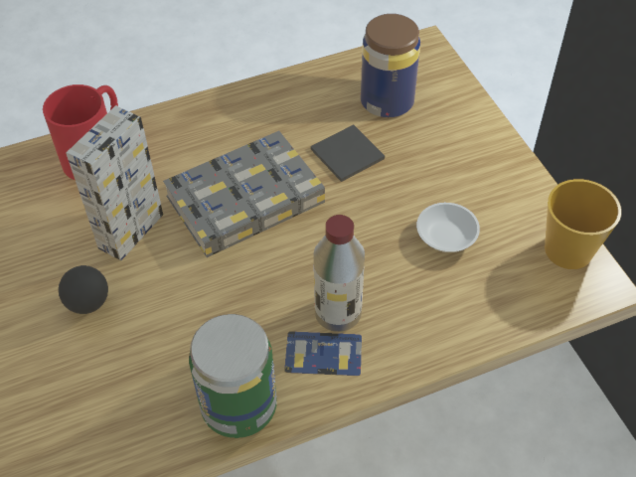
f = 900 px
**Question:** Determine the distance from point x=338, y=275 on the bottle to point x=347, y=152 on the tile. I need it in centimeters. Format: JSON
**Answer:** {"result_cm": 29.7}

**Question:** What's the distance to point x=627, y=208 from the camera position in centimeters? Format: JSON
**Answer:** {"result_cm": 151.4}

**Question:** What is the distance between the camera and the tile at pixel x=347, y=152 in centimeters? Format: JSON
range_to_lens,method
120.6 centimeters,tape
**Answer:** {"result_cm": 120.6}

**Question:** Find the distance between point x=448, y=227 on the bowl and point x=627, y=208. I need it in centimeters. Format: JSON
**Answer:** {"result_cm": 52.6}

